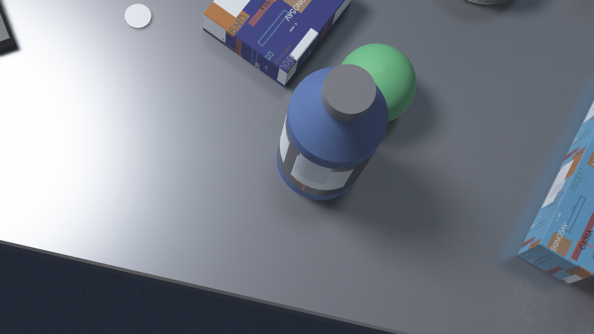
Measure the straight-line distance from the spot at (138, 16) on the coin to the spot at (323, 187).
193 millimetres.
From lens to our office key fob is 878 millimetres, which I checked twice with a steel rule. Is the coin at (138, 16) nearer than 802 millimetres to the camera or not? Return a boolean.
True
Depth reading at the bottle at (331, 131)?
500 millimetres.
